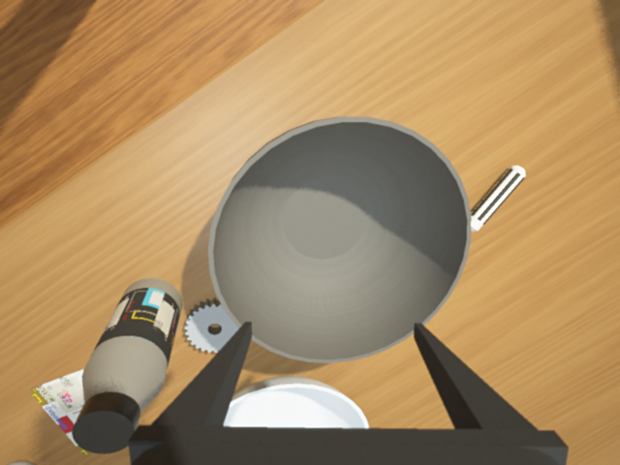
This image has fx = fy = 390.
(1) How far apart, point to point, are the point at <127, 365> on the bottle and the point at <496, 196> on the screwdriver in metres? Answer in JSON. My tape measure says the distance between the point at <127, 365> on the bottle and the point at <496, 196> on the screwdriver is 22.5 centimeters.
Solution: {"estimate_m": 0.225}
